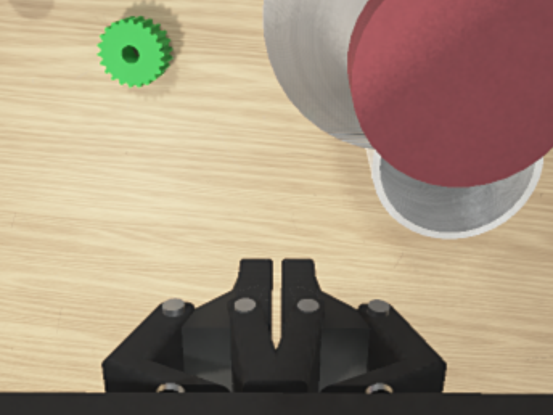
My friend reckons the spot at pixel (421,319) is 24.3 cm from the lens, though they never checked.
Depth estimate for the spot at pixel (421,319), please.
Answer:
33.6 cm
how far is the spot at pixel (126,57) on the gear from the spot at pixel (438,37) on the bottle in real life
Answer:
23 cm
